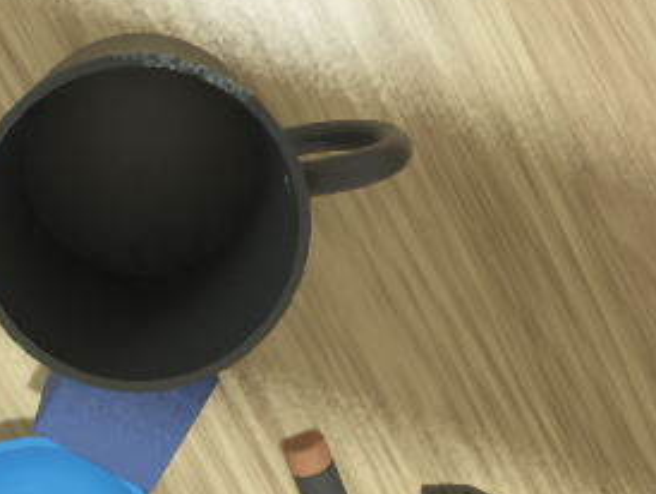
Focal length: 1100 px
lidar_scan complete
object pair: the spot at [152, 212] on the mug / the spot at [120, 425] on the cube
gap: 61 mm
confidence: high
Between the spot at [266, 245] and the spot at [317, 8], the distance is 80 mm.
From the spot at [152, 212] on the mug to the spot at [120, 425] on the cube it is 61 mm.
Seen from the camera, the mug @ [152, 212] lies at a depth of 314 mm.
